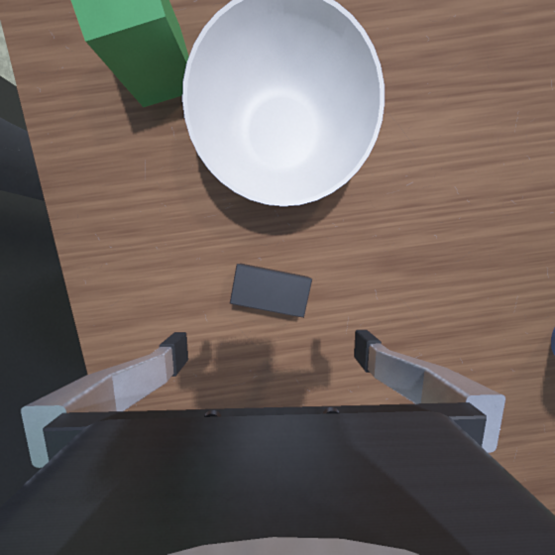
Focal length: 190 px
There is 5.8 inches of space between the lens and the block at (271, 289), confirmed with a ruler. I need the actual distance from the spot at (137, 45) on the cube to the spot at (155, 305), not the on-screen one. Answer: 6.9 inches.
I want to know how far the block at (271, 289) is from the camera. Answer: 5.8 inches.
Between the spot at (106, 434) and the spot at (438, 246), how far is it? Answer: 9 inches.
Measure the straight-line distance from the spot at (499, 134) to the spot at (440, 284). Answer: 5.2 inches.
